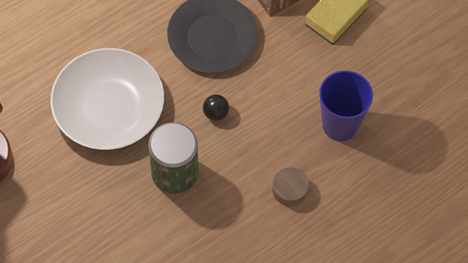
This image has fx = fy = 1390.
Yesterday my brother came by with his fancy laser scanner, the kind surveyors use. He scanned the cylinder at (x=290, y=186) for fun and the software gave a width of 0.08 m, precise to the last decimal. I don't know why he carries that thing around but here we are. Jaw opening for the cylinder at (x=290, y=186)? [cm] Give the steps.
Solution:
Real size ~ 8.0 cm (from the question)
No estimate is needed, so the answer is 8.0 cm.
